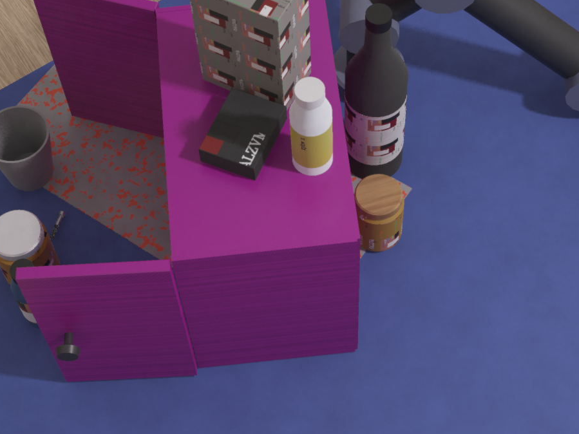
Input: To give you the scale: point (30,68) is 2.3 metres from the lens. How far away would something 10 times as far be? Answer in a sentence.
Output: That comes to 23 metres.
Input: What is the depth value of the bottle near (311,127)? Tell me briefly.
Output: 1.01 metres from the camera.
